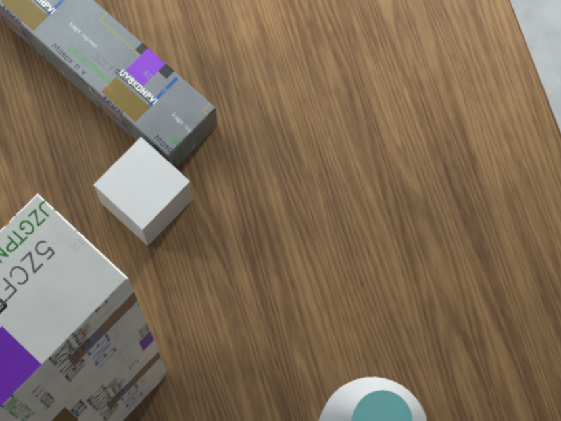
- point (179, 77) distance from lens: 0.905 m
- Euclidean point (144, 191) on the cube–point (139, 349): 0.152 m
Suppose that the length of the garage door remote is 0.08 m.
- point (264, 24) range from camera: 0.956 m
